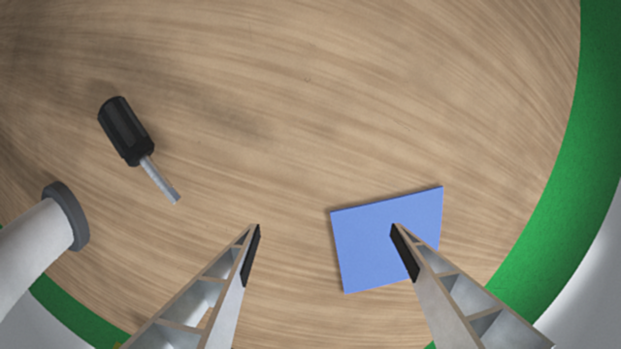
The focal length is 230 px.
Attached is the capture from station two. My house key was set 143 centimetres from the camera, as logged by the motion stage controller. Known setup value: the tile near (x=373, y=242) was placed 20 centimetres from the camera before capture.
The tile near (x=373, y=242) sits 20 centimetres from the camera.
